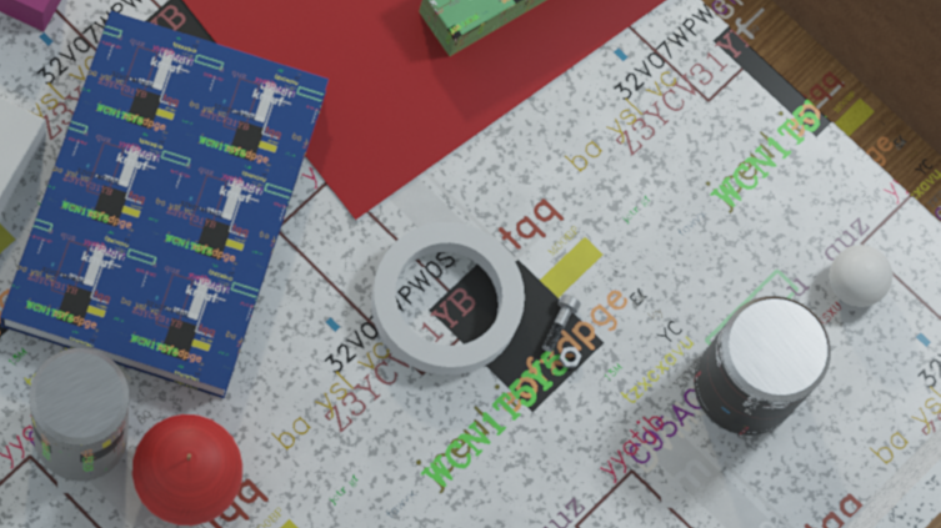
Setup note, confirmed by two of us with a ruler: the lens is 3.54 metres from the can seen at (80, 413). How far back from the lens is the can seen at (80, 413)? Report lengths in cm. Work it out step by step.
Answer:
Distance from the camera ≈ 354.0 cm (your figure)
No estimate is needed, so the answer is 354.0 cm.
